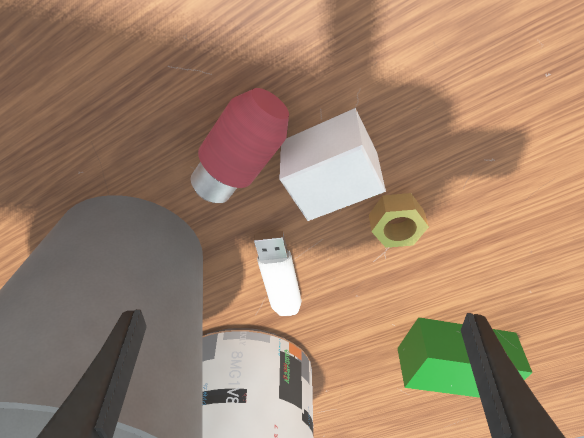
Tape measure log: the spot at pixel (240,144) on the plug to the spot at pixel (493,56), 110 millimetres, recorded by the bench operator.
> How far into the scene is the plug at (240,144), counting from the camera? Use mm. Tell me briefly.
Depth: 192 mm.
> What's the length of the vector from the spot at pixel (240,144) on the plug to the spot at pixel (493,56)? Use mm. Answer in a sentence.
It comes to 110 mm.
